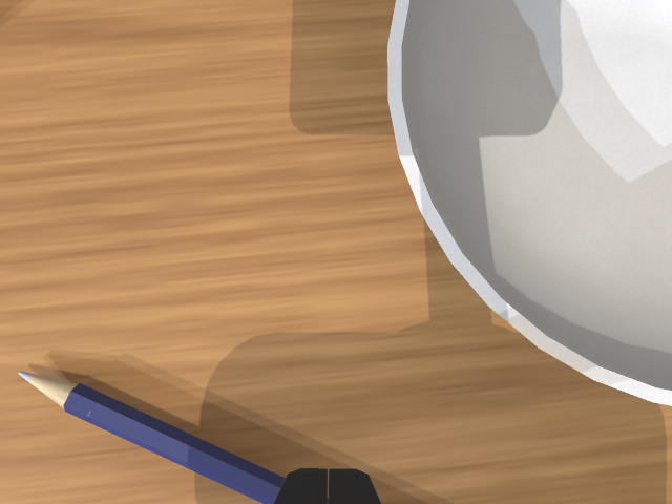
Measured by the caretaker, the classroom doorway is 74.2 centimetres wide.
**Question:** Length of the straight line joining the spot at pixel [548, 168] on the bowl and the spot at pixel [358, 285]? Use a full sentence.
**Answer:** The Euclidean distance from the spot at pixel [548, 168] on the bowl to the spot at pixel [358, 285] measures 6 centimetres.

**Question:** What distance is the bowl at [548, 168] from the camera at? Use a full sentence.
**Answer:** Along the camera's viewing axis, the bowl at [548, 168] is 16.2 centimetres out.

